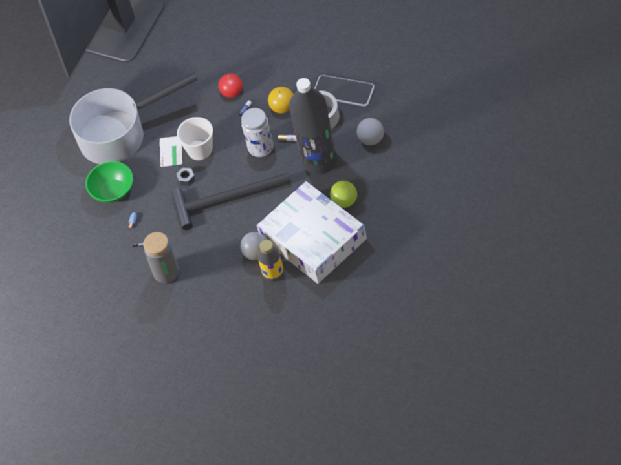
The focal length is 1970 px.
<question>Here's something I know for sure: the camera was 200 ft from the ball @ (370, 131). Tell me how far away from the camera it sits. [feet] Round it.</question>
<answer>About 16 ft, going by the photo. Is 200 ft a typo?</answer>
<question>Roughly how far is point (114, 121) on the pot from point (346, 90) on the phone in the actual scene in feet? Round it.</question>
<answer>2 ft</answer>
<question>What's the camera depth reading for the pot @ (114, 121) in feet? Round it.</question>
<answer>16 ft</answer>
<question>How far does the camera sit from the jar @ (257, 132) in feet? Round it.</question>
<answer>16 ft</answer>
